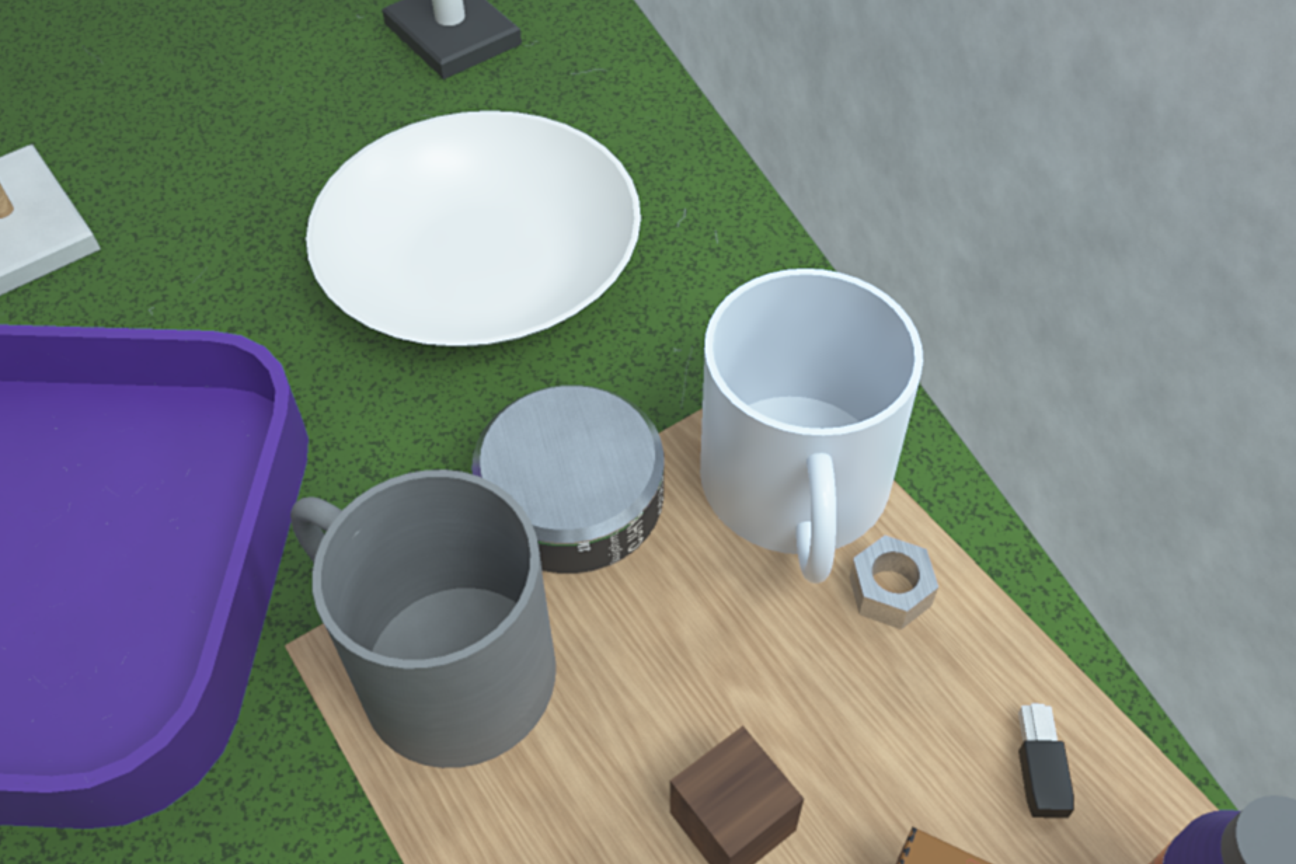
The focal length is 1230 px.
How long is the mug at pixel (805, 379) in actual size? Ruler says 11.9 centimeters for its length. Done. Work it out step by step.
Physical size: about 11.9 cm (given)
There's nothing to calculate: the length is 11.9 cm.
